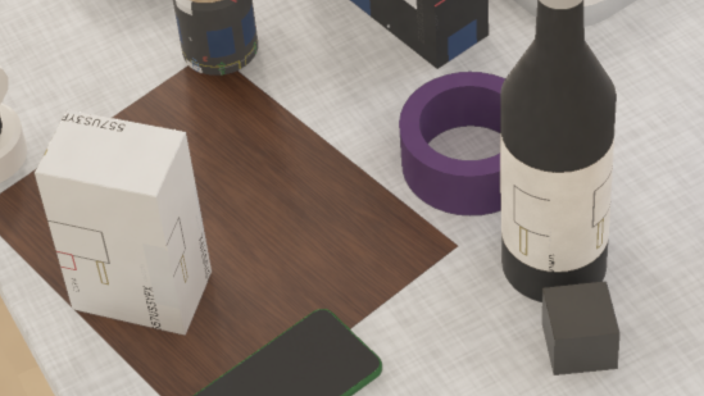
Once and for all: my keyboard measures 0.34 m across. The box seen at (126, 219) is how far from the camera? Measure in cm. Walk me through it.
Actual size ≈ 10.8 cm
Edges: (53, 236), (199, 208)
Size in the image = √((199 - 53)² + (236 - 208)²) = 149 px
Focal length ≈ 1890 px
Depth = focal length · actual size / size in the image = 1890 · 10.8 / 149 = 137.0 cm
